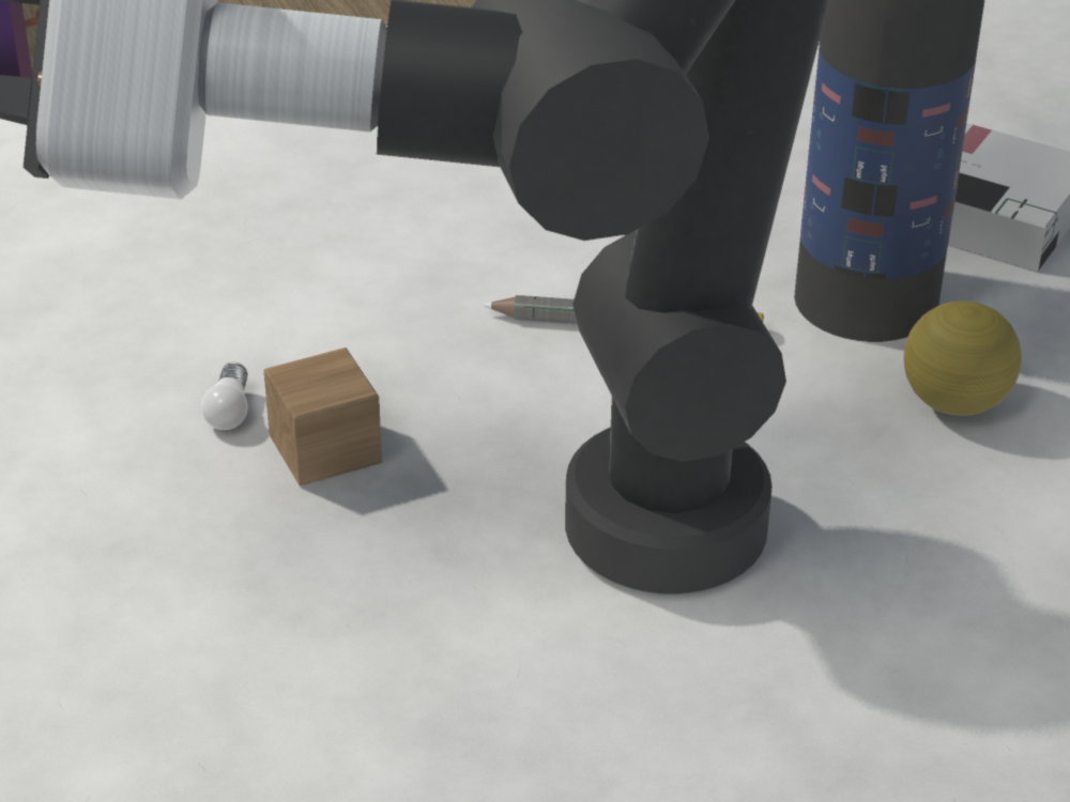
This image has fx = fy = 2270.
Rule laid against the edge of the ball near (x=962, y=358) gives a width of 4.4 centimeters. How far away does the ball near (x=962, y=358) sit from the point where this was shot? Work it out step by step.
Real size = 4.4 cm (as stated)
Edge pixels: (921, 399), (1003, 317)
Apparent size = √((1003 - 921)² + (399 - 317)²) = 116 px
Depth = focal length × real size / apparent size = 2270 × 4.4 / 116 = 86.1 cm
